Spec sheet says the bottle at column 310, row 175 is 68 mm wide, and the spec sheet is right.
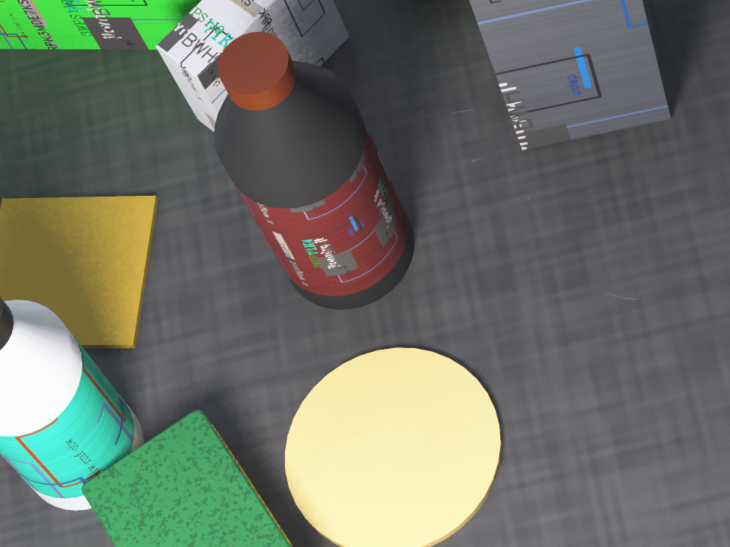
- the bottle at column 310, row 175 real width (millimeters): 68
